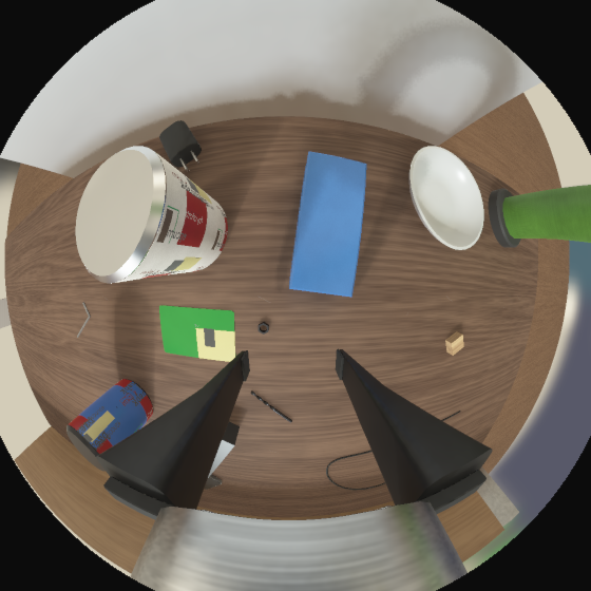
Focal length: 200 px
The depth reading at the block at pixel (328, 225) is 5 inches.
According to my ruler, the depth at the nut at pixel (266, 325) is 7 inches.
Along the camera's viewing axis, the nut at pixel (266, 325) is 7 inches out.
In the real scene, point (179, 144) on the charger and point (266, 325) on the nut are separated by 7 inches, point to point.
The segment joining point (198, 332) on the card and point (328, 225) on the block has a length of 6 inches.
